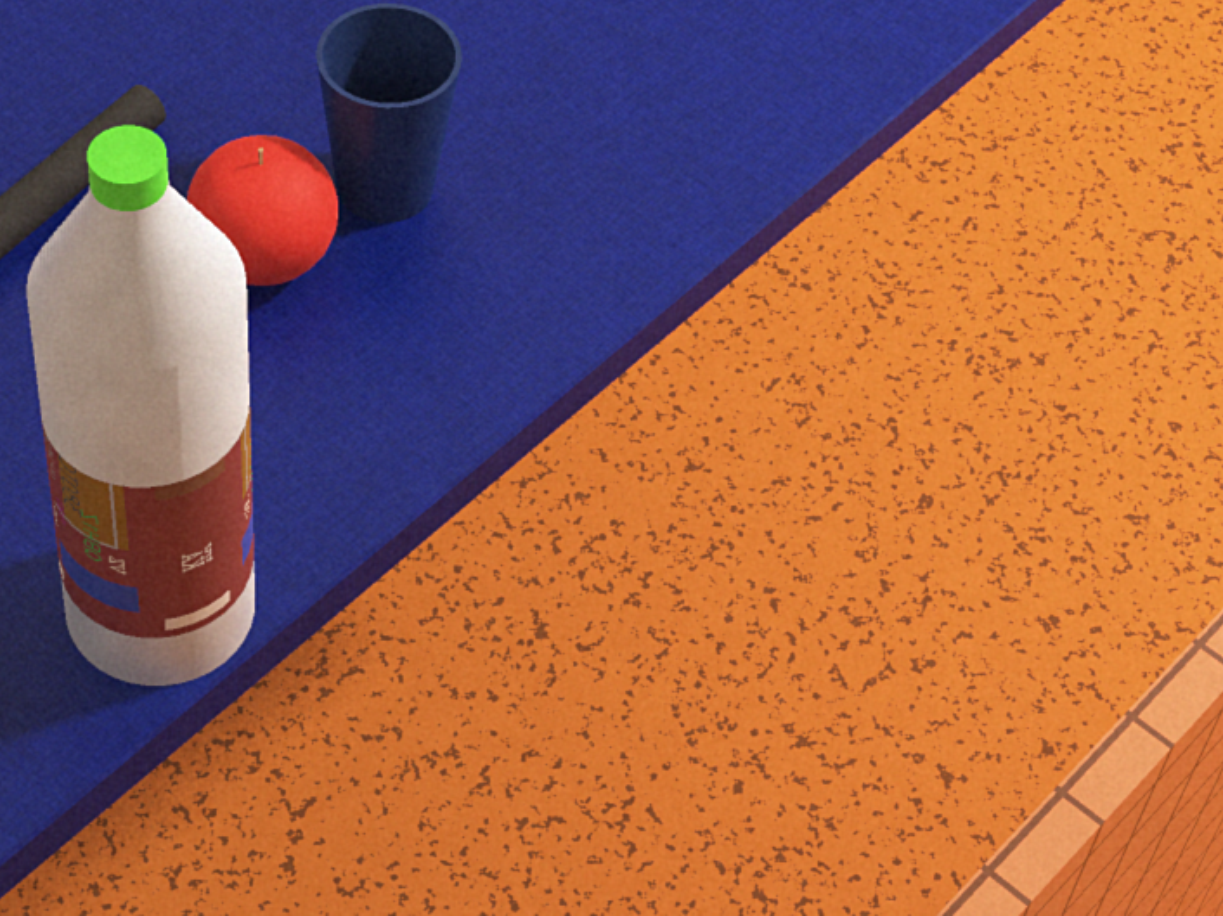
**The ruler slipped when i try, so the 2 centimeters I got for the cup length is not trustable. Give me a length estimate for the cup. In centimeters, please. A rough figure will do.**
Maybe 11 centimeters.

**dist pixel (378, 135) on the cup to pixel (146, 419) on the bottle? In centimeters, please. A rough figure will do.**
They're about 31 centimeters apart.

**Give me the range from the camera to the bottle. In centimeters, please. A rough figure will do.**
112 centimeters, roughly.

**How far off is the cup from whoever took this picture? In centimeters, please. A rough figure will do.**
Looks like 140 centimeters.

